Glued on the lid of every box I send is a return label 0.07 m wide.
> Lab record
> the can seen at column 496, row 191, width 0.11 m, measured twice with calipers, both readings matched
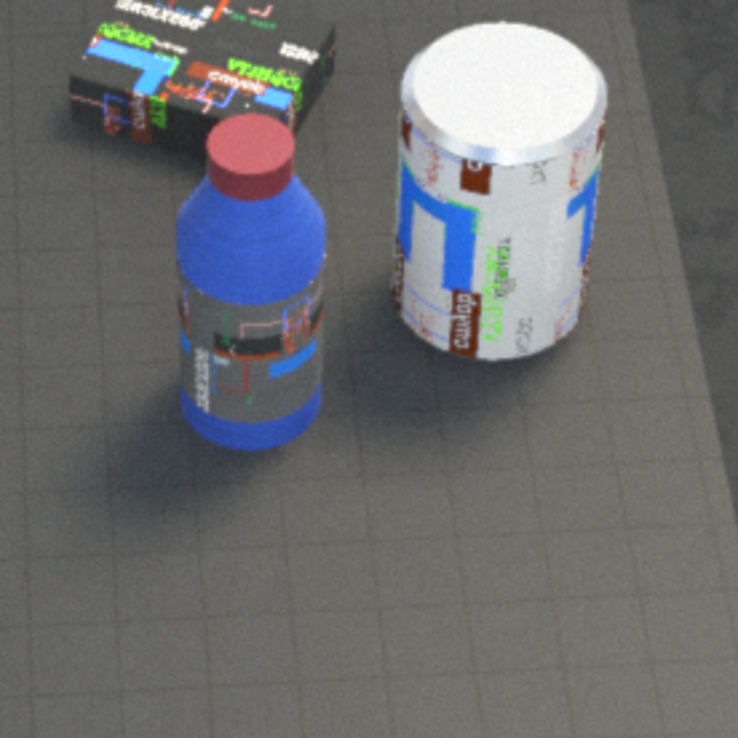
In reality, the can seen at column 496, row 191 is 0.11 m wide.
